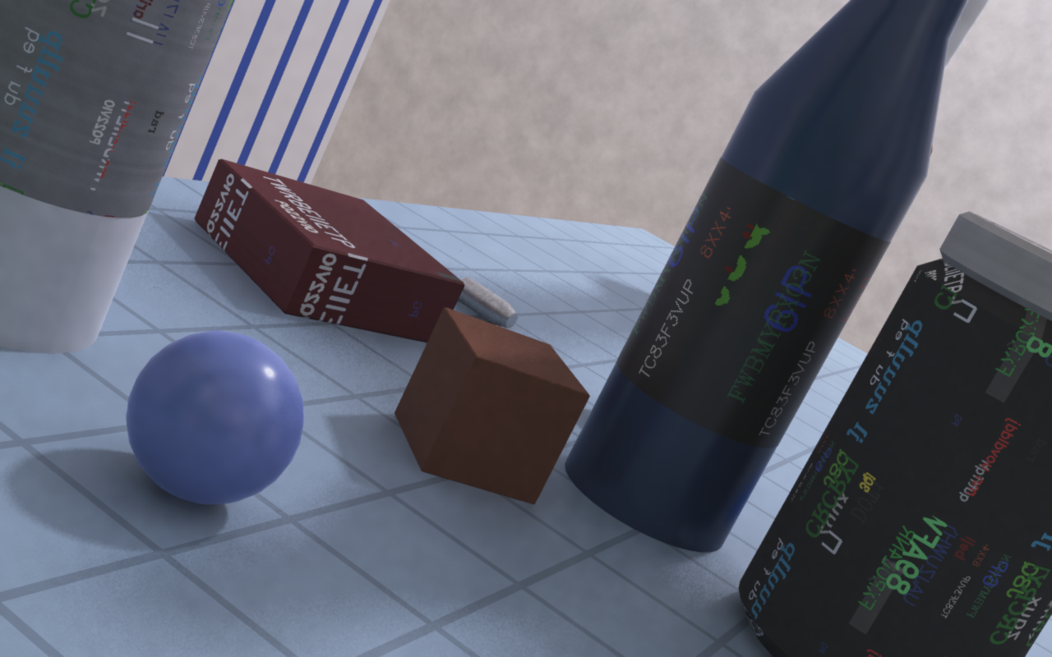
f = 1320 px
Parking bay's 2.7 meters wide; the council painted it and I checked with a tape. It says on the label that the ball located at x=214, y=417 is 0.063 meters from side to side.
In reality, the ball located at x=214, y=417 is 0.063 meters wide.
